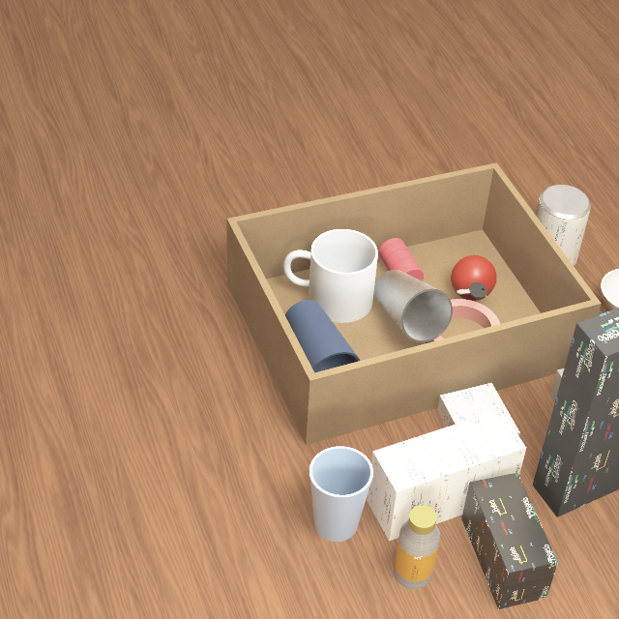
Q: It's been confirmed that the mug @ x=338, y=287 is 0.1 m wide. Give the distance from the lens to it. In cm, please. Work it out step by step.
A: Physical size ≈ 10.0 cm (as stated)
Edge pixels: (313, 242), (372, 301)
Size in the image = √((372 - 313)² + (301 - 242)²) = 83 px
Focal length ≈ 1270 px
Distance from the camera = focal length × physical size / size in the image = 1270 × 10.0 / 83 = 153.0 cm
